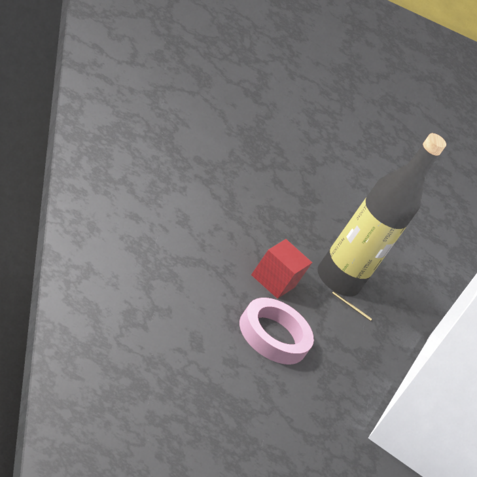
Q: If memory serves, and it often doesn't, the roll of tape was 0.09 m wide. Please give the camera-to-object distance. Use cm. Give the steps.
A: Real span ≈ 11.0 cm
Edges: (245, 310), (307, 351)
Span in pixels = sqrt((307 - 245)^2 + (351 - 310)^2) = 74 px
Focal length ≈ 2550 px
Distance from the camera = focal length * real span / span in pixels = 2550 * 11.0 / 74 = 379.1 cm
